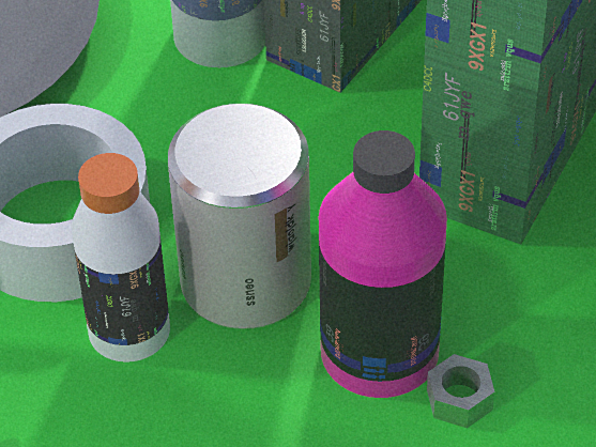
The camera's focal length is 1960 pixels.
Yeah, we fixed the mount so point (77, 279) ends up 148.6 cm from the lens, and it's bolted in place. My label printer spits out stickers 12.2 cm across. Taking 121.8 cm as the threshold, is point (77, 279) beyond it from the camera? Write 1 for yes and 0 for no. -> 1
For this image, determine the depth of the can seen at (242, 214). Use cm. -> ~137.4 cm
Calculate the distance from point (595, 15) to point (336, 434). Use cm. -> ~37.7 cm
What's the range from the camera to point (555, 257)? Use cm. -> ~152.1 cm
